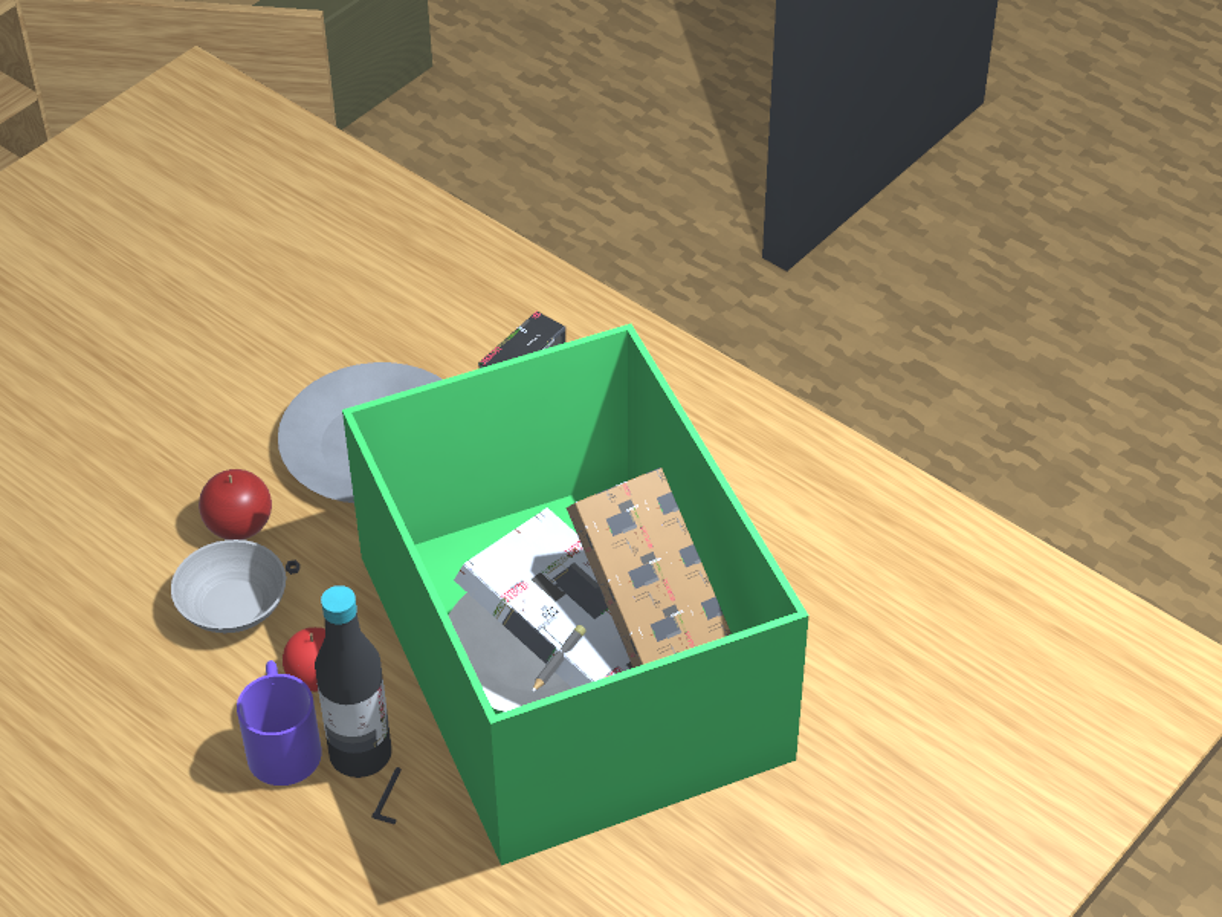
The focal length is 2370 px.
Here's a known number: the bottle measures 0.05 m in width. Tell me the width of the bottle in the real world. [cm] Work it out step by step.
Actual size ≈ 5.0 cm (as stated)
Answer: 5.0 cm
